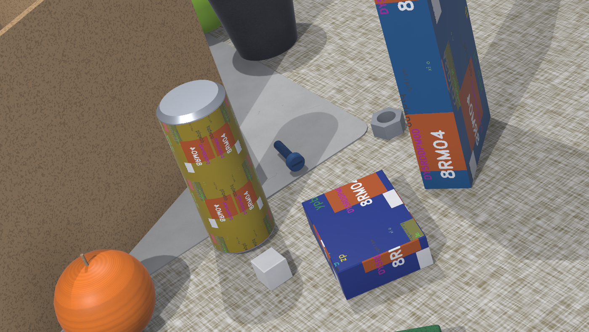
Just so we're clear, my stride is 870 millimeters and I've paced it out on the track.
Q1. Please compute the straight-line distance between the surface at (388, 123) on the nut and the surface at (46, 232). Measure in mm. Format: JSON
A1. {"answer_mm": 294}

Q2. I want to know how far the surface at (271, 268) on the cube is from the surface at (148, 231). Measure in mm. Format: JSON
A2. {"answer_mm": 153}

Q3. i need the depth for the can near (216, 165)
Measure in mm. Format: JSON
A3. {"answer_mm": 770}

